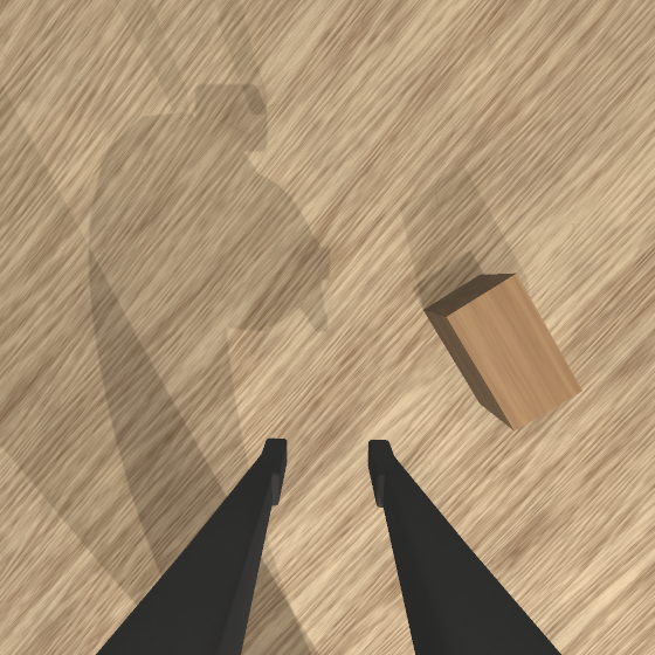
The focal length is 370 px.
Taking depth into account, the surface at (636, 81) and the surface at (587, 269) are 11 cm apart.
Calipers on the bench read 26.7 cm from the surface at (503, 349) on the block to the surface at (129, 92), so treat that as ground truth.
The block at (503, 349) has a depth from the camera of 20.2 cm.
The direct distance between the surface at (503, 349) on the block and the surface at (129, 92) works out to 26.7 cm.
